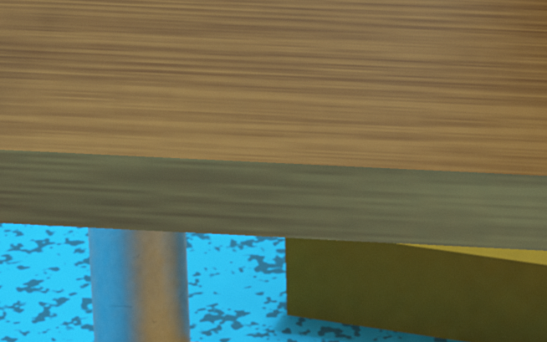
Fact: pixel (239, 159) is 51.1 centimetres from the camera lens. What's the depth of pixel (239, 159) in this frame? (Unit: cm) 51.1 centimetres
